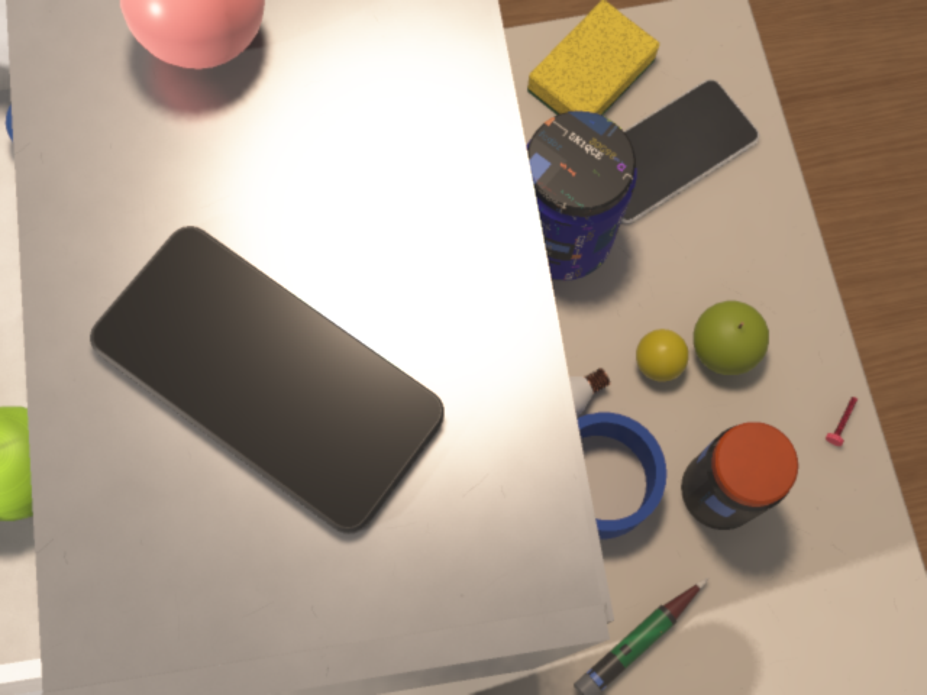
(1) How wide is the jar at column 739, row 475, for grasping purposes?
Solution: 6 centimetres
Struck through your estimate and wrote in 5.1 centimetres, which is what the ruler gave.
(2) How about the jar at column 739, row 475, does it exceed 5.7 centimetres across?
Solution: no
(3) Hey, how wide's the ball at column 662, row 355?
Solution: 3.5 centimetres
